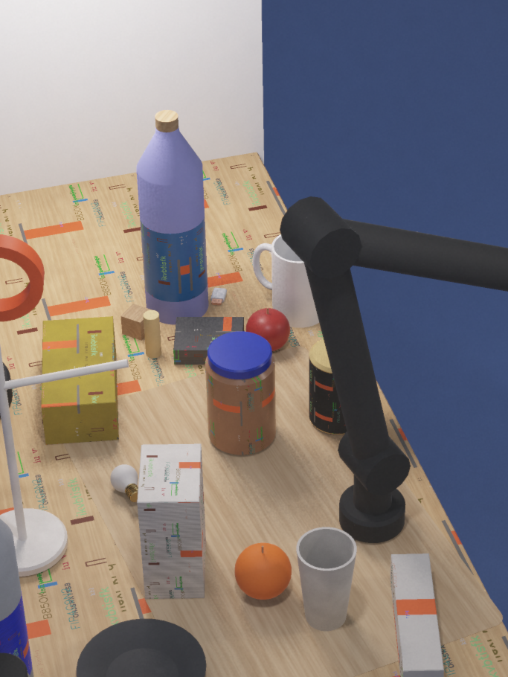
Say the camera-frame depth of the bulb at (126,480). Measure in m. 2.16
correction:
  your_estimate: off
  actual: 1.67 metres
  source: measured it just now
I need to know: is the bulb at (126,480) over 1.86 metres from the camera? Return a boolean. False
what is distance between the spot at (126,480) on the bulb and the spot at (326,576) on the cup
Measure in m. 0.26
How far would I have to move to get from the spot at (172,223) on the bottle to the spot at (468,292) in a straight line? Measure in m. 1.39
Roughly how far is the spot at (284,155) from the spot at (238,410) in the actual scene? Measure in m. 1.85
